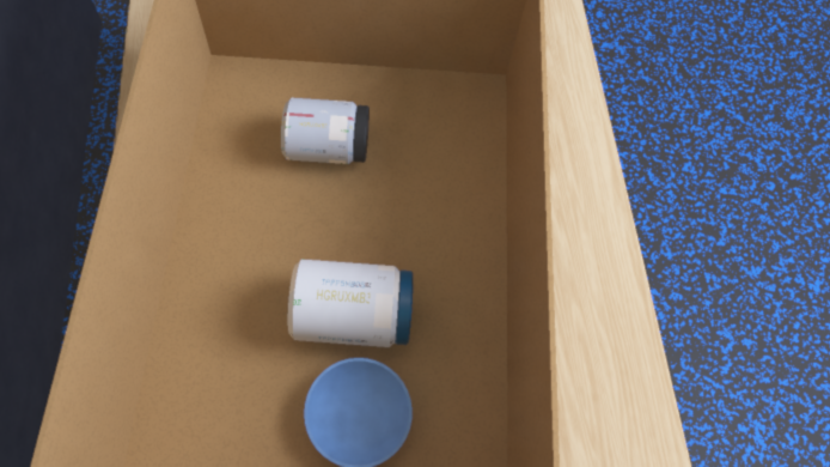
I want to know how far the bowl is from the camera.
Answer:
81.8cm
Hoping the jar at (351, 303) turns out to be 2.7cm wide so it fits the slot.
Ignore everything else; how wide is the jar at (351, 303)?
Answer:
8.1cm
